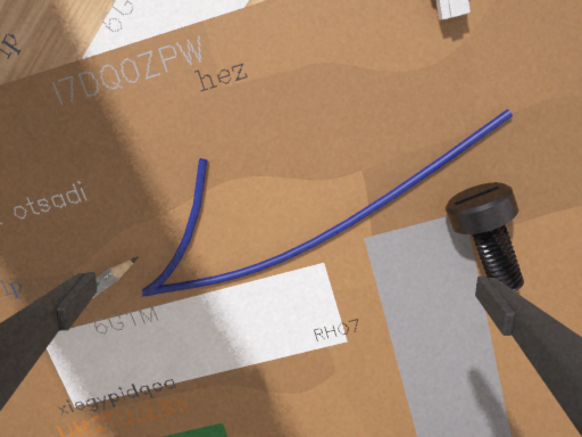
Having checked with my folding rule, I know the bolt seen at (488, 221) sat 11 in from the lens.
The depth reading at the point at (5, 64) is 12 in.
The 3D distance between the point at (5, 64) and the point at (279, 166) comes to 6 in.
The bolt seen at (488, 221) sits 11 in from the camera.
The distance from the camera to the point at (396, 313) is 13 in.
